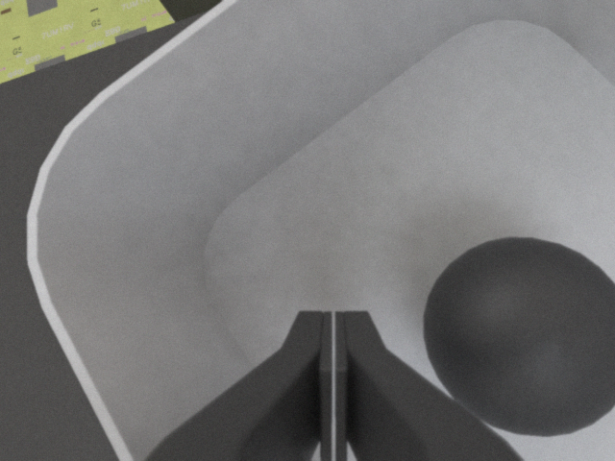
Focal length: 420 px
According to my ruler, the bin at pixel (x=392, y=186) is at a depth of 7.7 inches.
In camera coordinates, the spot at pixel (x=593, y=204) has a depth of 7 inches.
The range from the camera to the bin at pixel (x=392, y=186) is 7.7 inches.
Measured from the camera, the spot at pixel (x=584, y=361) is 4.3 inches away.
